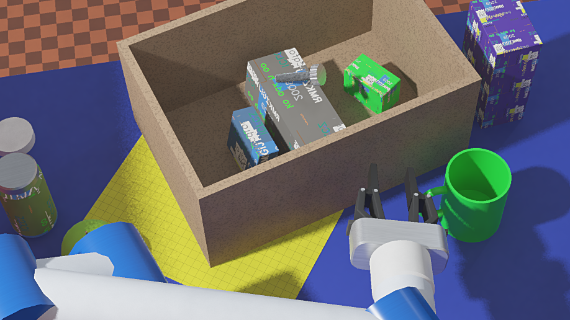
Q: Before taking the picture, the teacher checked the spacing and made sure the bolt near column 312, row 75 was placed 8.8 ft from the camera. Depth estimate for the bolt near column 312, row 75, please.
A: 8.8 ft
